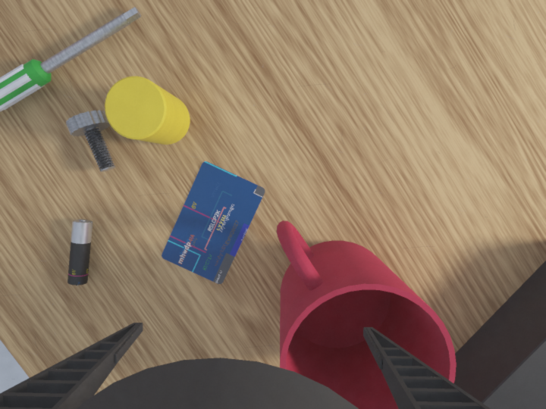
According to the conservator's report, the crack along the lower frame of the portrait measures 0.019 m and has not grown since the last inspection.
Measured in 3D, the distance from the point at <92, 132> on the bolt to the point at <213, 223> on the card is 0.11 m.
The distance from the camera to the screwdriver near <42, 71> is 0.274 m.
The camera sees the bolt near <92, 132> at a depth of 0.273 m.
